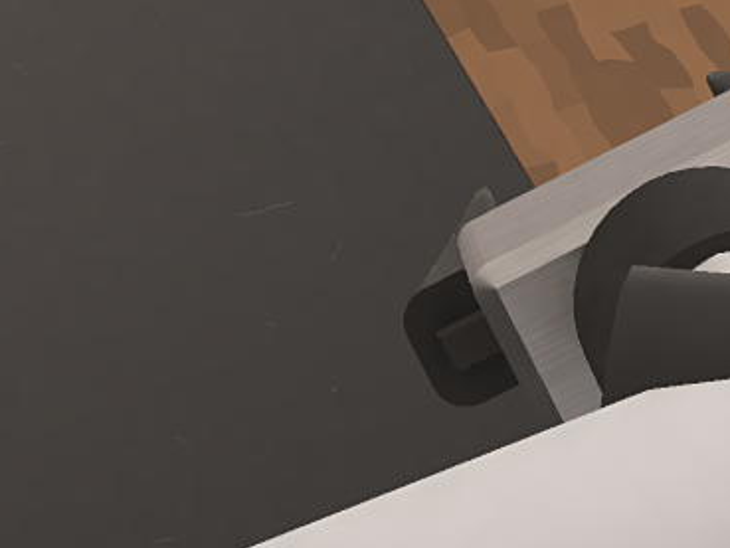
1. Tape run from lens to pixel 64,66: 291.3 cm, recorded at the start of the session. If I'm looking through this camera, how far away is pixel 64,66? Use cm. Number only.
291.3
